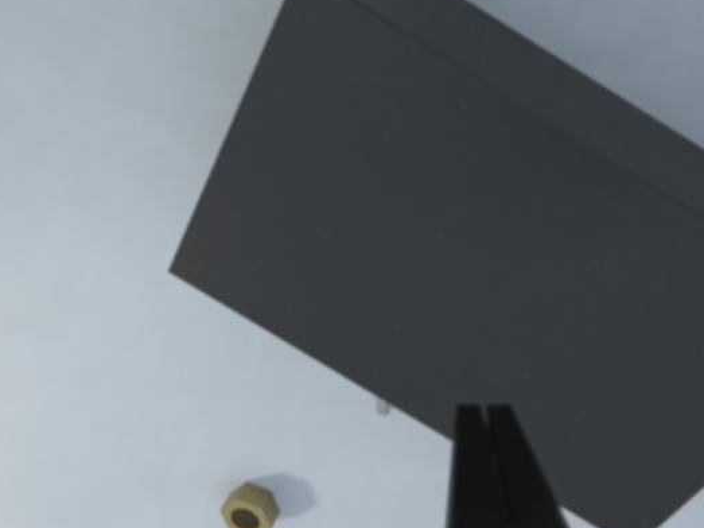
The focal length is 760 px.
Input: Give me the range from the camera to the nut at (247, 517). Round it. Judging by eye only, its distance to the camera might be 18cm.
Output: 32cm
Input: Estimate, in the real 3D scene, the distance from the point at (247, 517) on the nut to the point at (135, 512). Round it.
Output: 6cm
